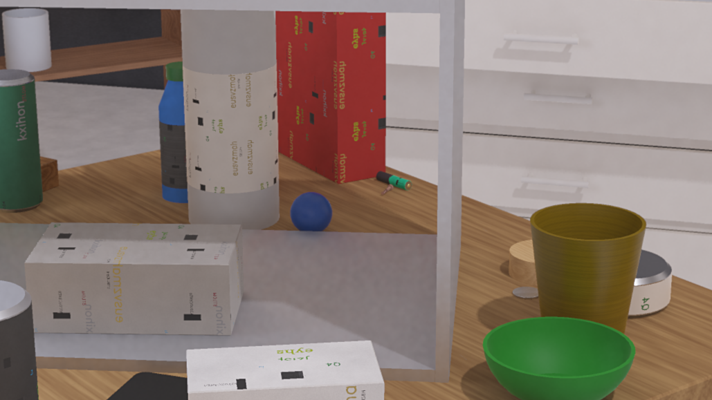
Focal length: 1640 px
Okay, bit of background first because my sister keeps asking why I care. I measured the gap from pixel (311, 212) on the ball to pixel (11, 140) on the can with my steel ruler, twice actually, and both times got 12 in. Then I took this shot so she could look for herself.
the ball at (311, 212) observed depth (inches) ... 60
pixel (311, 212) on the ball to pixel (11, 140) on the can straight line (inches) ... 12
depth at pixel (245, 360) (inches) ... 43
